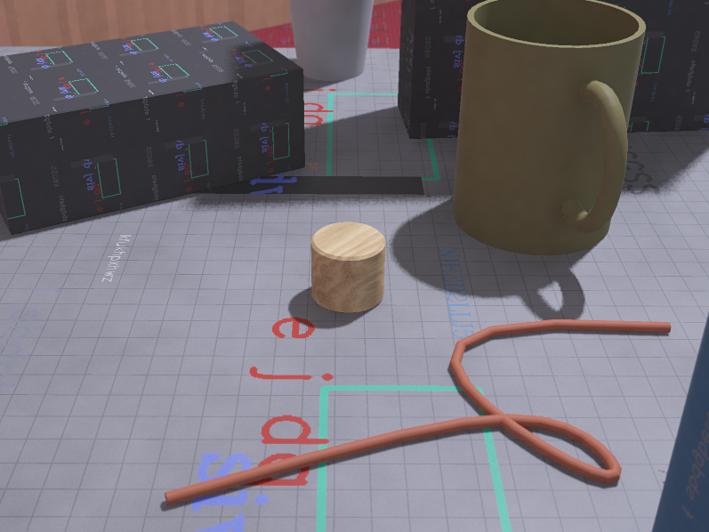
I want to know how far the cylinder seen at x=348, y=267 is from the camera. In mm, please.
408 mm, roughly.

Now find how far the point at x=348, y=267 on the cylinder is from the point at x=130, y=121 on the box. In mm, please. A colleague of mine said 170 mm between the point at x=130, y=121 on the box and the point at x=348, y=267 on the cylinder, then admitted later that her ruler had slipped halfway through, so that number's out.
About 155 mm, straight-line.

